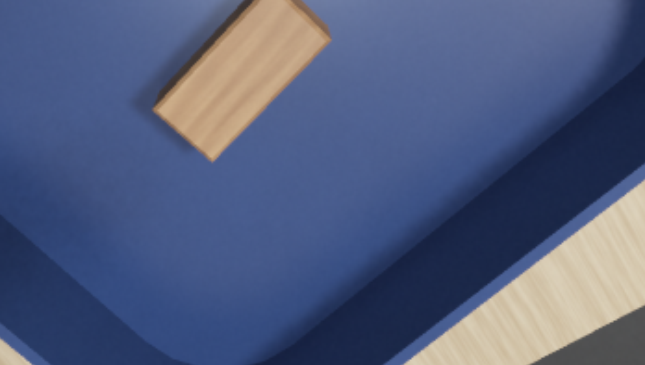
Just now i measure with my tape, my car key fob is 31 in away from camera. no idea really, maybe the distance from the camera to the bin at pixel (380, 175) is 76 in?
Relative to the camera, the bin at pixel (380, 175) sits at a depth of 15 in.
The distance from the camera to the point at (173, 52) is 14 in.
